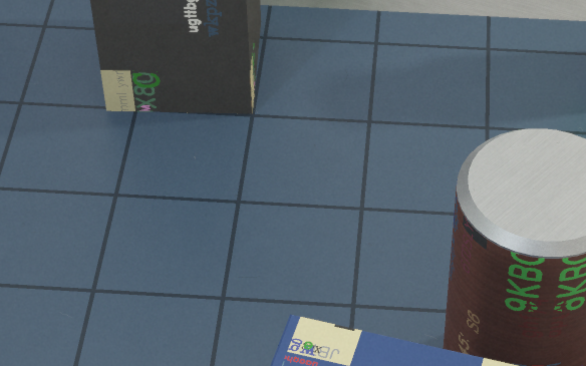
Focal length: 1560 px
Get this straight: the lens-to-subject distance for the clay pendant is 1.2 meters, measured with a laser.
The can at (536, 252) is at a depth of 0.562 meters.
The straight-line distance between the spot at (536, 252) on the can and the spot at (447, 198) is 0.181 meters.
